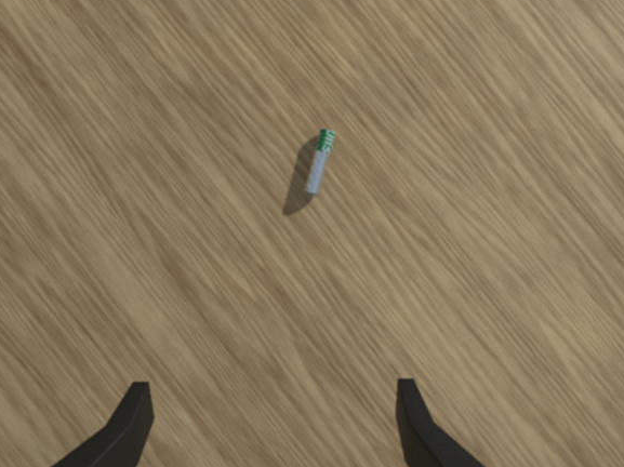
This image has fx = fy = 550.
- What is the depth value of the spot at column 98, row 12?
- 38.5 centimeters.
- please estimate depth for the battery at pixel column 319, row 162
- 36.8 centimeters.
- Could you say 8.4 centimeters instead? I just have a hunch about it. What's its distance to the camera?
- 36.8 centimeters.
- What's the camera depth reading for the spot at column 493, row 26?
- 37.6 centimeters.
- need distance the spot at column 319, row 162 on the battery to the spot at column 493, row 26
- 15.1 centimeters.
